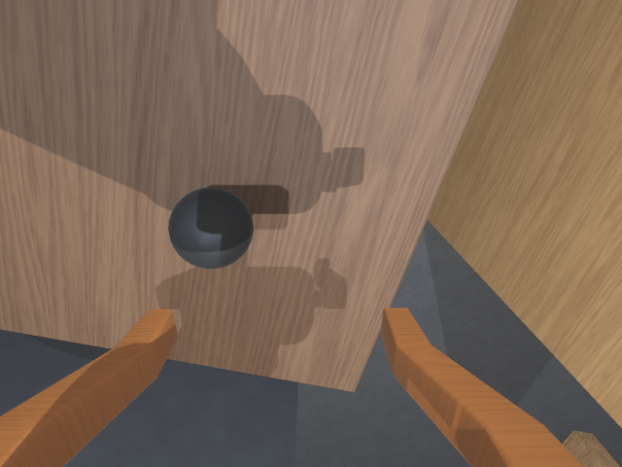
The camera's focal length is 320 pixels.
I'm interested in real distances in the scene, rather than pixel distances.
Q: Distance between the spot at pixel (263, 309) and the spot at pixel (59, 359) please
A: about 63.1 centimetres
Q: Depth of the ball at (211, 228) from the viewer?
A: about 19.7 centimetres
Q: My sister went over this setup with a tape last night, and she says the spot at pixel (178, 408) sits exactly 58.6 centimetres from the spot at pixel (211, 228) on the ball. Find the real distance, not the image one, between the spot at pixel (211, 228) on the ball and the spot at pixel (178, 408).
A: 58.6 centimetres
